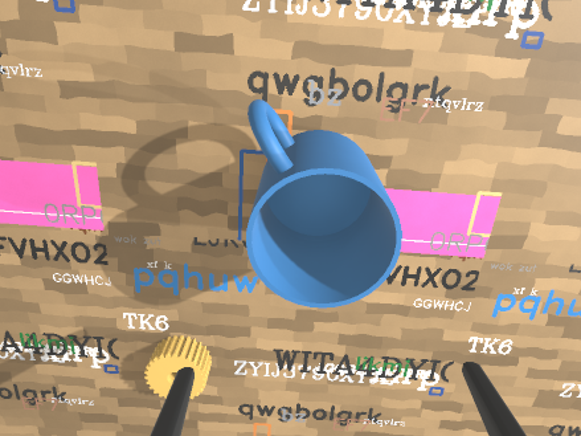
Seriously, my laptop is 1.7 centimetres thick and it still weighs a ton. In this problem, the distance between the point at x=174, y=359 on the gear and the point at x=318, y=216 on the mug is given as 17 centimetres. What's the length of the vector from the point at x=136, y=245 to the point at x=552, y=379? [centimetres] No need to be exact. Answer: 38
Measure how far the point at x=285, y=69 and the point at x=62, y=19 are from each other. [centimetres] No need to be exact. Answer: 15
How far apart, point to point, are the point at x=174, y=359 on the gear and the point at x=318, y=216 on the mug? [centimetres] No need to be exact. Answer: 17
